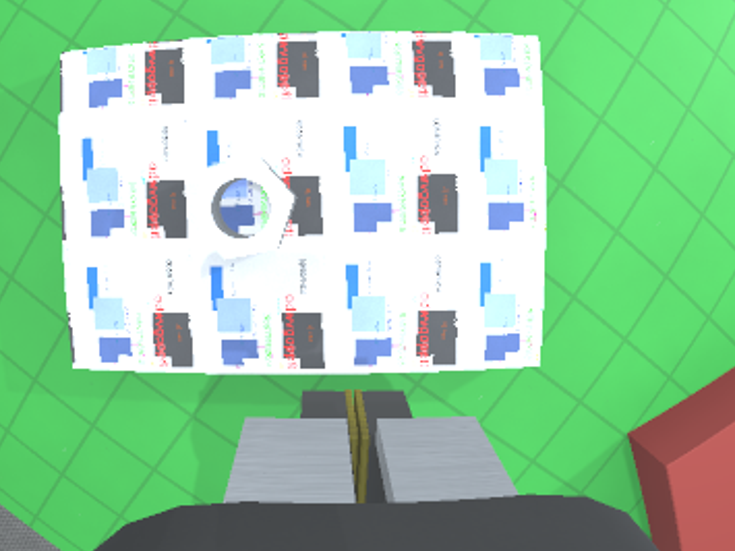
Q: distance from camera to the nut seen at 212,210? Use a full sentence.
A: The nut seen at 212,210 has a depth from the camera of 232 millimeters.
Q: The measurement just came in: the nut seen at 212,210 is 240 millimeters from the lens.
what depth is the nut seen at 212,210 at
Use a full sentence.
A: The depth of the nut seen at 212,210 is 240 millimeters.
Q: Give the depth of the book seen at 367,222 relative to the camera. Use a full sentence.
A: The book seen at 367,222 sits 264 millimeters from the camera.
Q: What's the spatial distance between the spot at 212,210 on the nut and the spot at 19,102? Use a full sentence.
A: Taking depth into account, the spot at 212,210 on the nut and the spot at 19,102 are 141 millimeters apart.
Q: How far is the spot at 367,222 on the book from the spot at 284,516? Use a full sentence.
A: Between the spot at 367,222 on the book and the spot at 284,516, the distance is 204 millimeters.
